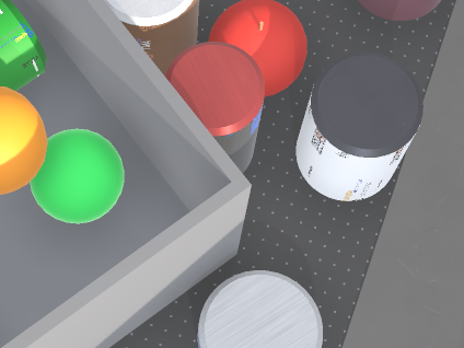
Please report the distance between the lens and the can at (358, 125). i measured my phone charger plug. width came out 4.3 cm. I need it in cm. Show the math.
Physical span ≈ 7.0 cm
Edges: (308, 102), (405, 150)
Apparent span = sqrt((405 - 308)^2 + (150 - 102)^2) = 108 px
Focal length ≈ 1270 px
Distance = focal length * physical span / apparent span = 1270 * 7.0 / 108 = 82.3 cm
